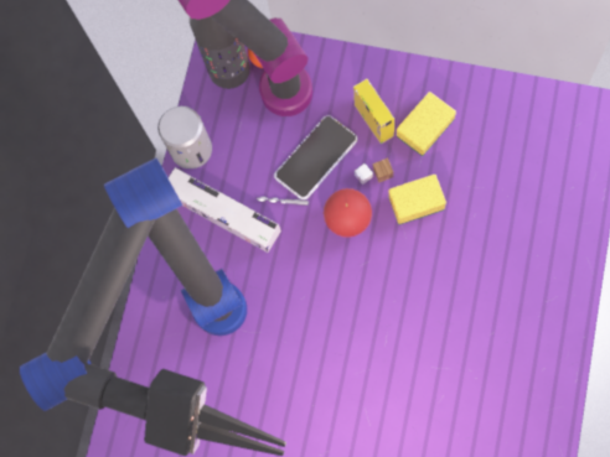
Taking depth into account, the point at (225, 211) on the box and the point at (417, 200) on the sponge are 0.33 metres apart.
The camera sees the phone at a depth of 1.76 metres.
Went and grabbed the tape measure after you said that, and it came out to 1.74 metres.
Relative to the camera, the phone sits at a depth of 1.74 metres.
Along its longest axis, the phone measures 0.15 metres.
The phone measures 0.07 metres across.
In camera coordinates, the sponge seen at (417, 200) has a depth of 1.69 metres.
